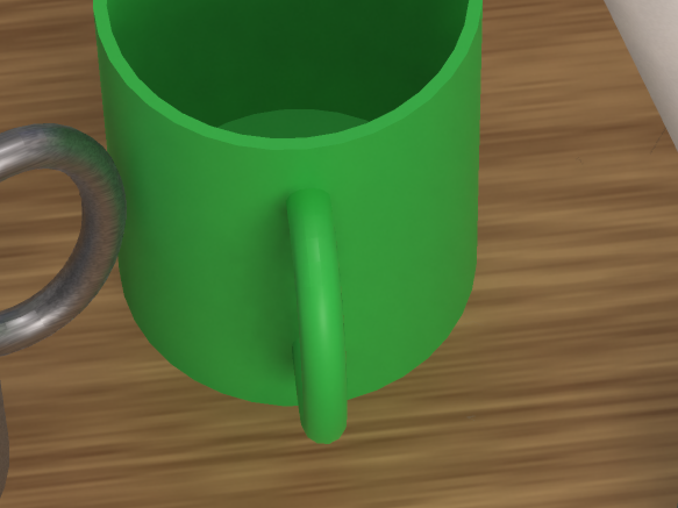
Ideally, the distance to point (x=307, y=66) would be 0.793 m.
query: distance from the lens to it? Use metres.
1.053
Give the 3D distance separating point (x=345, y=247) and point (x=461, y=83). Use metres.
0.046
